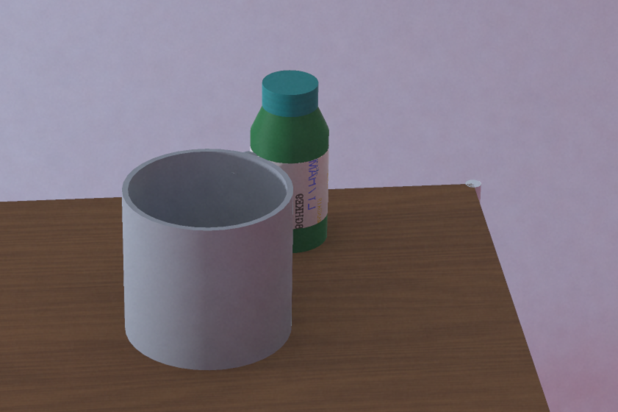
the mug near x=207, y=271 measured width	0.08 meters
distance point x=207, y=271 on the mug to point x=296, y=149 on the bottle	0.13 meters
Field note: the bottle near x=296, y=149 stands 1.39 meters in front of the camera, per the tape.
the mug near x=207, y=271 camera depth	1.29 meters
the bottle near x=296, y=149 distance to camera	1.39 meters
